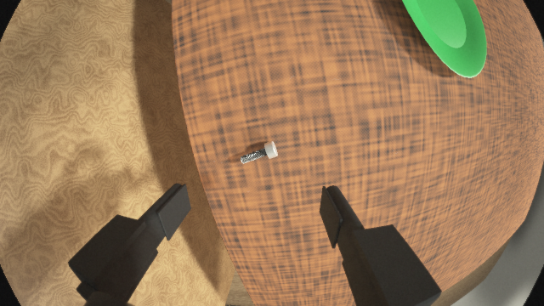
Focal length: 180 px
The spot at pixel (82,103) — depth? 15.7 centimeters
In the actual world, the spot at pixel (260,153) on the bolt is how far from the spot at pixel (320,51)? 11.1 centimeters
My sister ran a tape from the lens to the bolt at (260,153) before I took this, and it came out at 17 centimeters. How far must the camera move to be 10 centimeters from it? 7 centimeters
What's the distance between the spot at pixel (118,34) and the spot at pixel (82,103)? 16.6 centimeters
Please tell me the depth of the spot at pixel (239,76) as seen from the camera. 16.2 centimeters
